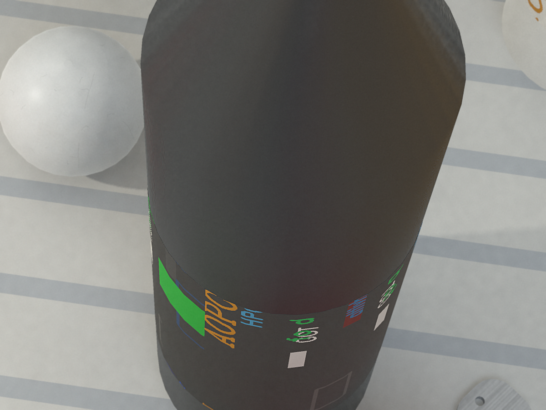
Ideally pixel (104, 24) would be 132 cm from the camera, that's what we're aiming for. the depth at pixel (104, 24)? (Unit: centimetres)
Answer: 68.5
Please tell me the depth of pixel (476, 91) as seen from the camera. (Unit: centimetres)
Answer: 68
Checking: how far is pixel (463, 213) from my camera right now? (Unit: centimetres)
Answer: 65.4
